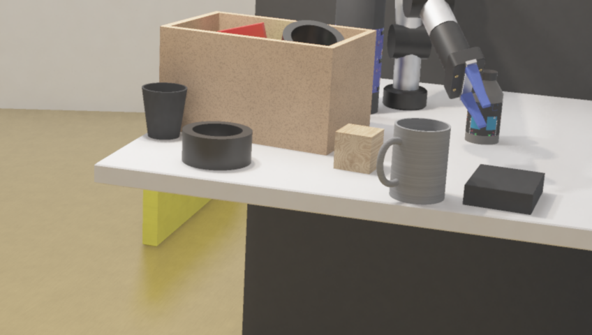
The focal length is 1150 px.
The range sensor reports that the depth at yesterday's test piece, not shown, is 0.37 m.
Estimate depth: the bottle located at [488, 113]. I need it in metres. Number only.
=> 1.89
